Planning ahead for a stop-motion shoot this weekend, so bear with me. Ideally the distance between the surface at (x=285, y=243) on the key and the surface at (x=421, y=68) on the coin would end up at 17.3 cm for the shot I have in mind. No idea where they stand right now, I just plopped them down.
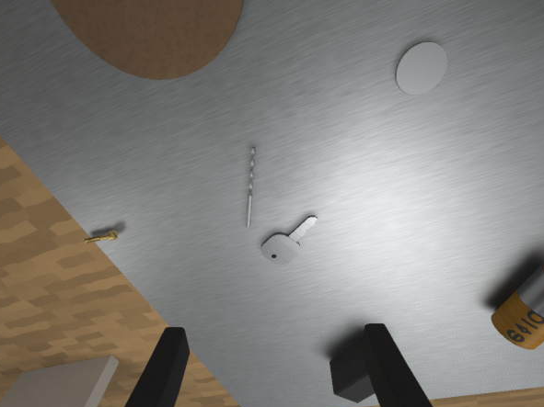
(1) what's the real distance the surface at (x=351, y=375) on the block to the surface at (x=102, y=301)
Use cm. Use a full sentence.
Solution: Going straight from the surface at (x=351, y=375) on the block to the surface at (x=102, y=301) covers 128 cm.
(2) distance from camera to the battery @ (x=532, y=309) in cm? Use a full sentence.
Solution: Relative to the camera, the battery @ (x=532, y=309) sits at a depth of 21 cm.
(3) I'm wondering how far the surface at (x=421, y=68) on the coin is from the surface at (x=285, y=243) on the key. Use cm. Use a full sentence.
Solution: Measured point to point, the surface at (x=285, y=243) on the key and the surface at (x=421, y=68) on the coin are 13.7 cm apart.
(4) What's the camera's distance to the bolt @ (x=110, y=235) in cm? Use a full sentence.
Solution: Along the camera's viewing axis, the bolt @ (x=110, y=235) is 21 cm out.
